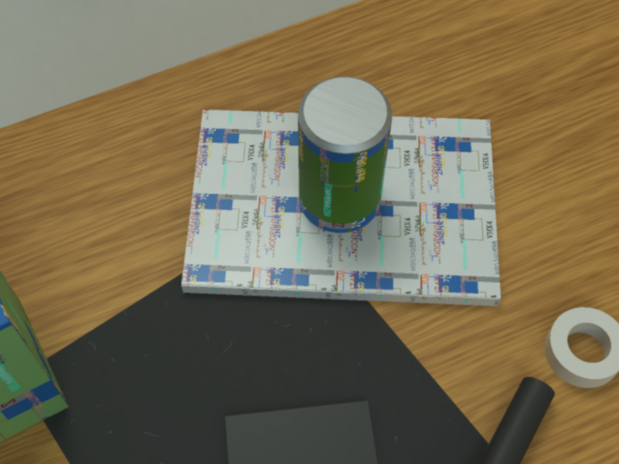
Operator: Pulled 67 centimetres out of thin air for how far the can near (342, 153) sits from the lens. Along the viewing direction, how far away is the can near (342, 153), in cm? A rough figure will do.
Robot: 64 centimetres
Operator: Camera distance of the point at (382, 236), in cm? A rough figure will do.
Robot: 74 centimetres
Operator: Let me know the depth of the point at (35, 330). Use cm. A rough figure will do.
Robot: 72 centimetres
